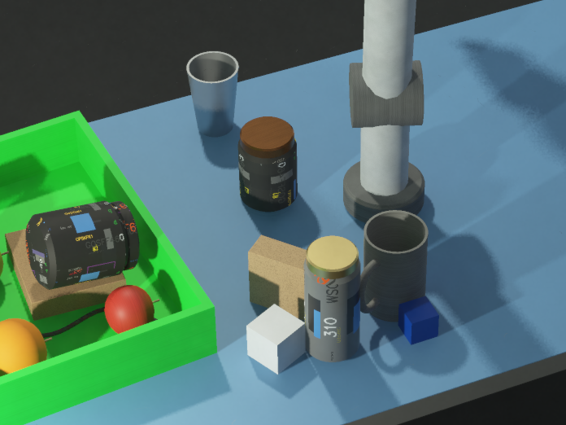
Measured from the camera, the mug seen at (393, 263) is 230 cm away.
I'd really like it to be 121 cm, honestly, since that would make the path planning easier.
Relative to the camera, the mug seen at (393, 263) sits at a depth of 230 cm.
